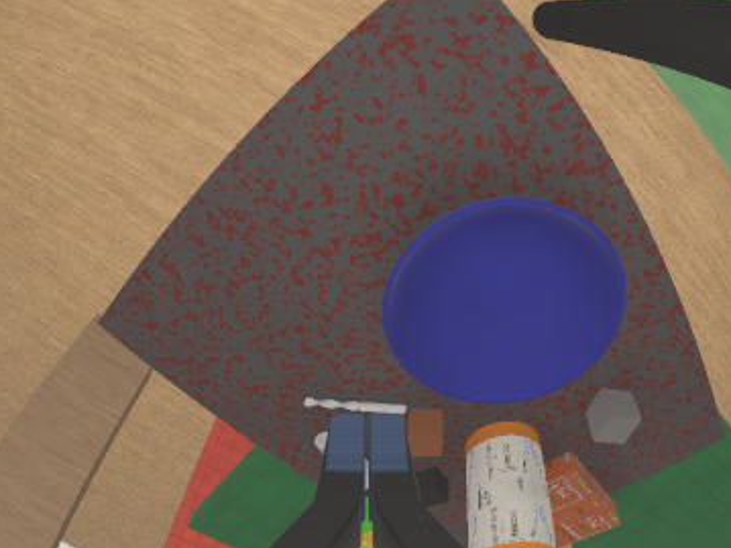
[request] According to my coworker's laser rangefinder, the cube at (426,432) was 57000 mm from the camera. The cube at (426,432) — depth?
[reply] I think there's been a mix-up: it looks like 332 mm, not 57000 mm.
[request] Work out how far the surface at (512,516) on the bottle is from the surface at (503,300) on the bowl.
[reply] About 152 mm.
